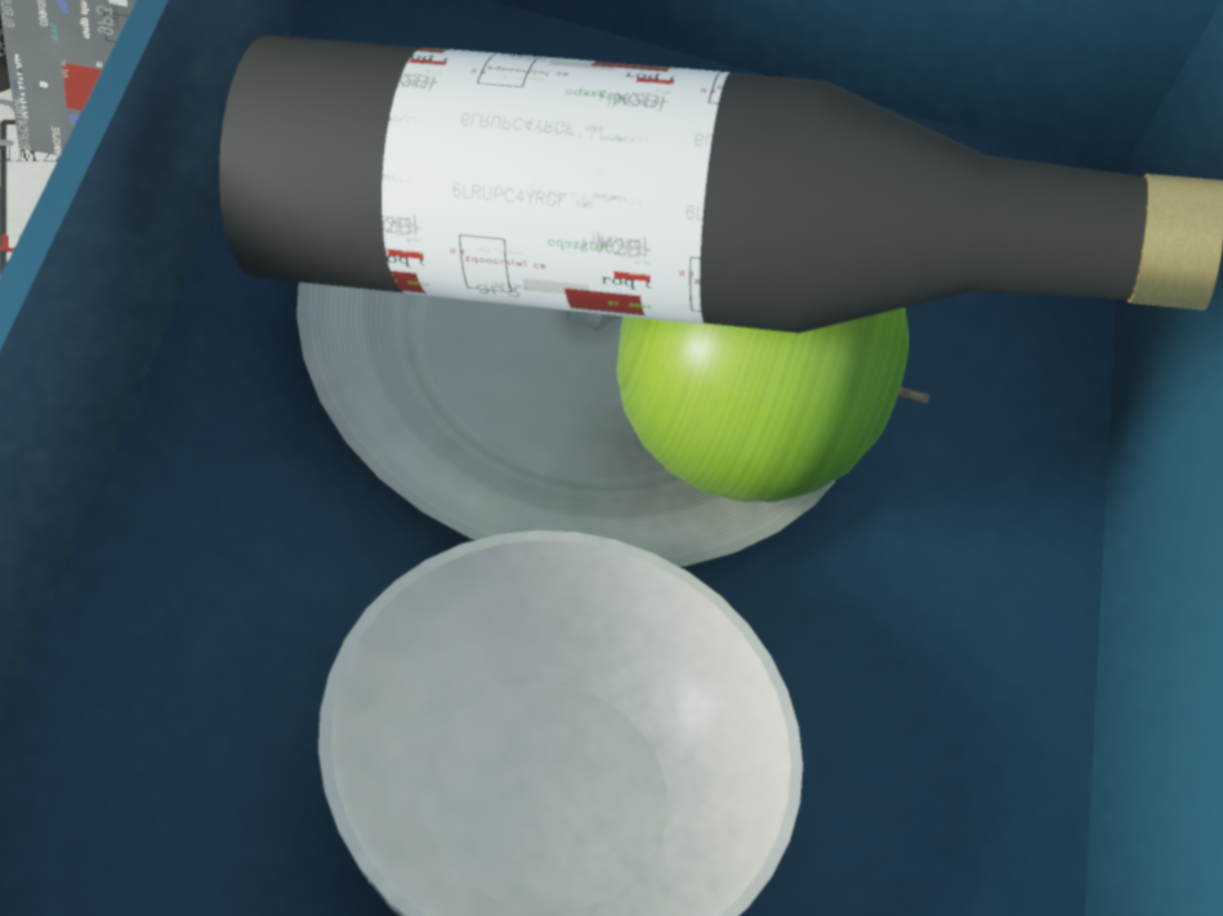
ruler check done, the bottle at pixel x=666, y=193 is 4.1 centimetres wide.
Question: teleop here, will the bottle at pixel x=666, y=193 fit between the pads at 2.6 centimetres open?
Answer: no

